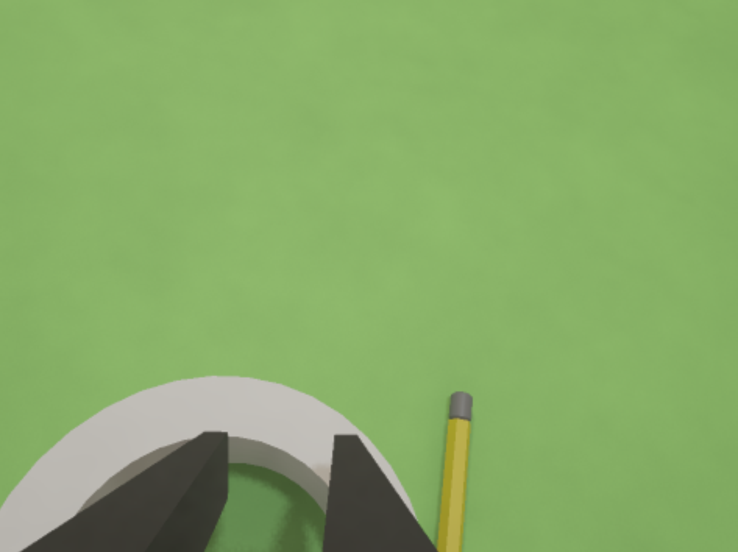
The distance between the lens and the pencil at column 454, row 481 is 0.188 meters.
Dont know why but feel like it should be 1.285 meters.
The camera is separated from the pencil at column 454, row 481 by 0.188 meters.
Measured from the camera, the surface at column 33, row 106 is 0.24 meters away.
